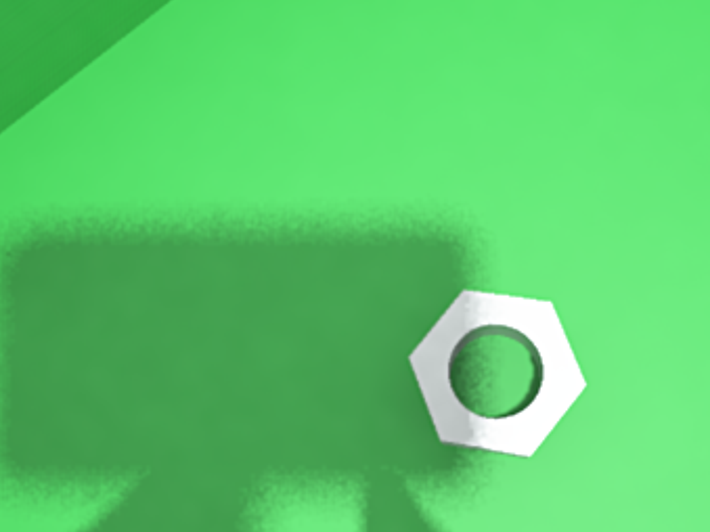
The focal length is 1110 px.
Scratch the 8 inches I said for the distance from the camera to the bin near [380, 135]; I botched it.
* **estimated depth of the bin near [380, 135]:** 10 inches
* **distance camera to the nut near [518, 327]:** 9 inches
